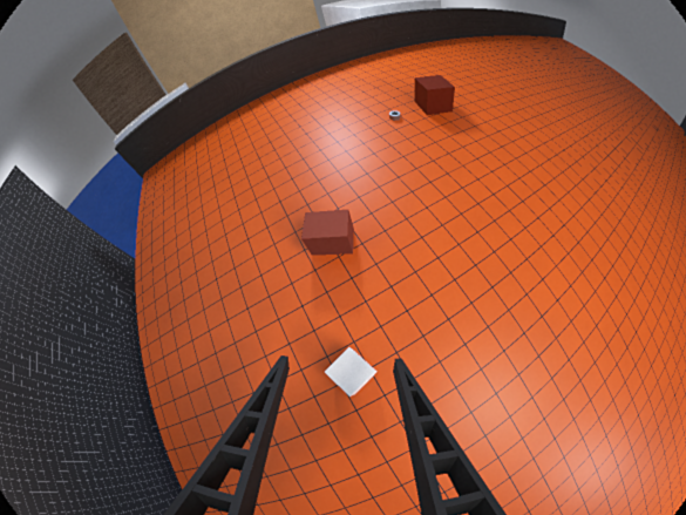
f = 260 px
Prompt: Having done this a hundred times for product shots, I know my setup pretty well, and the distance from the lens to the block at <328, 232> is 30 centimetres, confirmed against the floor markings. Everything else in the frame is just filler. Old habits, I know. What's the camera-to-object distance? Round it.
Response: According to the information above, 30 centimetres.

